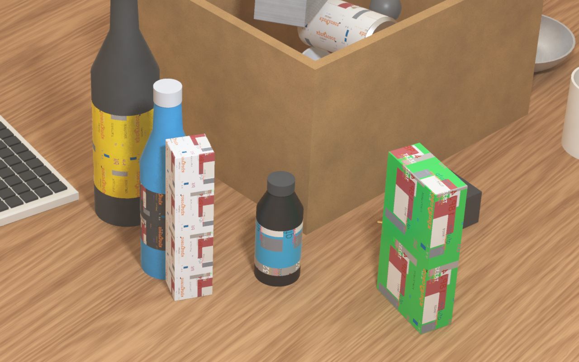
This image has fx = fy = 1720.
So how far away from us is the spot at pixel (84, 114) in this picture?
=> ~7.1 ft
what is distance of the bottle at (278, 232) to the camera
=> ~6.1 ft
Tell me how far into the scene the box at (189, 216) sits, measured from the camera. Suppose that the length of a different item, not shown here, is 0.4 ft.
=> ~5.9 ft
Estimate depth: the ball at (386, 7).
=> ~6.9 ft
